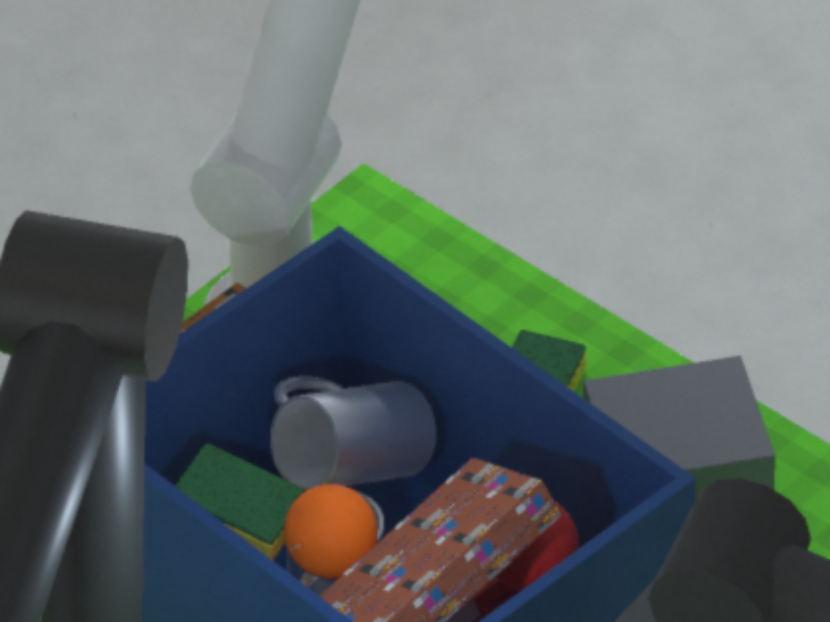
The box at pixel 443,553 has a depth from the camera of 4.42 m.
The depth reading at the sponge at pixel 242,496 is 4.56 m.
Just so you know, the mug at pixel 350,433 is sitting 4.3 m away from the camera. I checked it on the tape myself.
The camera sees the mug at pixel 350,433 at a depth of 4.3 m.
